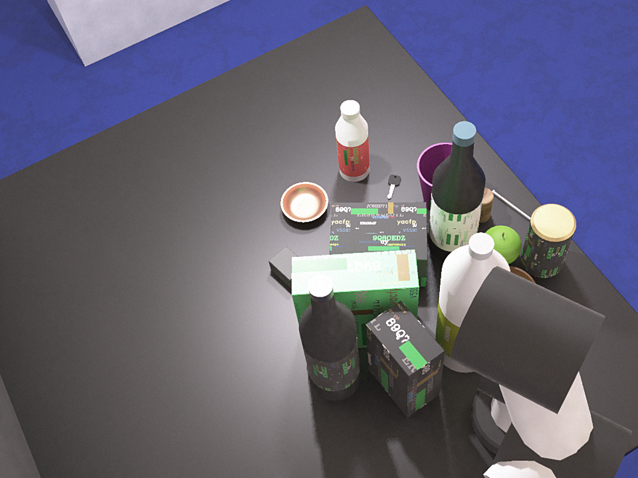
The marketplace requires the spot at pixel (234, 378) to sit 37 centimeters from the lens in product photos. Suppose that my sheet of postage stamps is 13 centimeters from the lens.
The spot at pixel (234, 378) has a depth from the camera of 128.6 centimeters.
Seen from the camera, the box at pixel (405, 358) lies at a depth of 110.6 centimeters.
